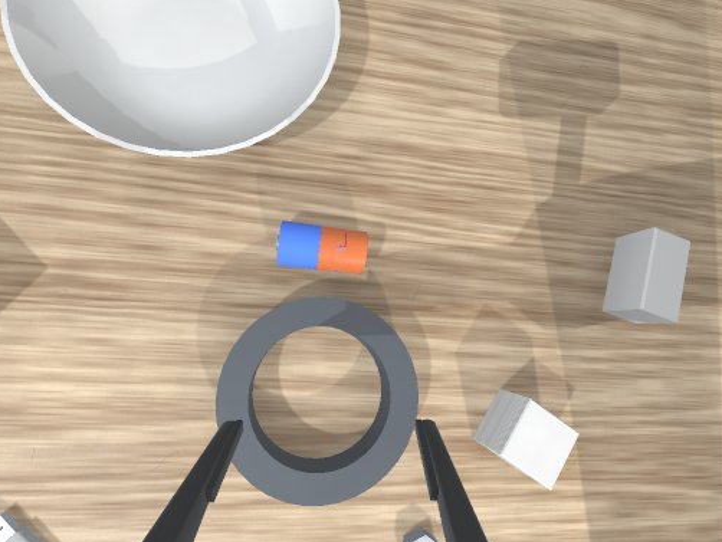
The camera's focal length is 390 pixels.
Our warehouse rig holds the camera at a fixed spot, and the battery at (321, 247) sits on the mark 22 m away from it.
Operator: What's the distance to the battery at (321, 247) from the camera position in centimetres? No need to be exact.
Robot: About 22 centimetres, going by the photo. Is 22 m a typo?
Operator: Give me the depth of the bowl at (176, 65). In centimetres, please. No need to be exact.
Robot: Close to 24 centimetres.
